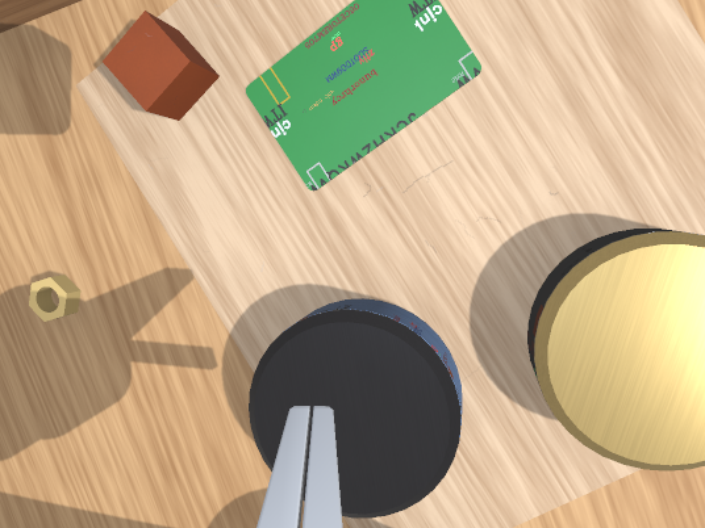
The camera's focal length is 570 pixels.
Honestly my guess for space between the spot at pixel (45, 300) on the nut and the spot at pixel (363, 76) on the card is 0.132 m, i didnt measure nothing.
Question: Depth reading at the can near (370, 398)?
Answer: 0.216 m

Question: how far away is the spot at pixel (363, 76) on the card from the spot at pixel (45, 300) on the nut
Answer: 0.184 m

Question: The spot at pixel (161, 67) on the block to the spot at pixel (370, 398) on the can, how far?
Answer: 0.153 m

